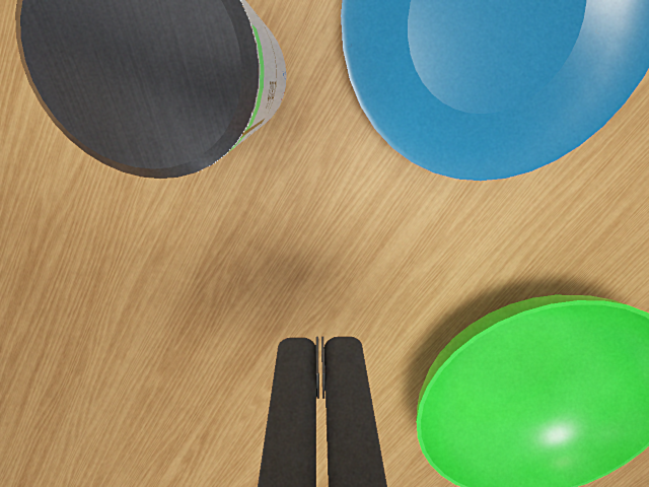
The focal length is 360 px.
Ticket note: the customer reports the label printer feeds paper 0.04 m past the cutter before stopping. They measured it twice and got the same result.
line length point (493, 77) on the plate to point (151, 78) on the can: 0.19 m
